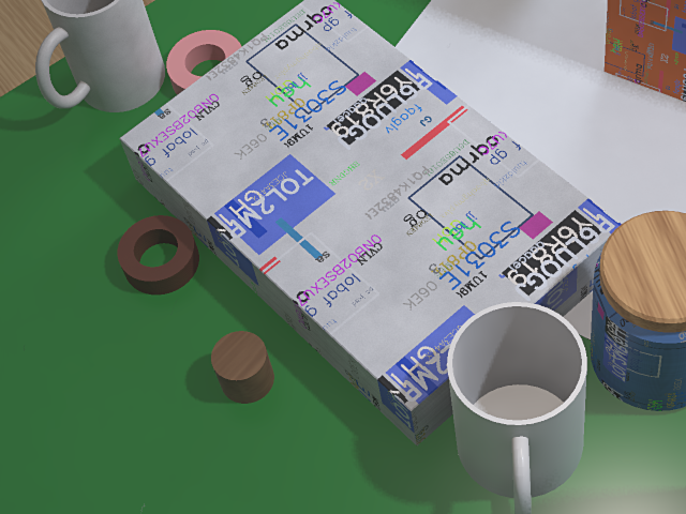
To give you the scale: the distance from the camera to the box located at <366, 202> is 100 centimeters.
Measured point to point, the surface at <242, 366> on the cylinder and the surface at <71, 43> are 27.7 centimeters apart.
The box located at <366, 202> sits 100 centimeters from the camera.
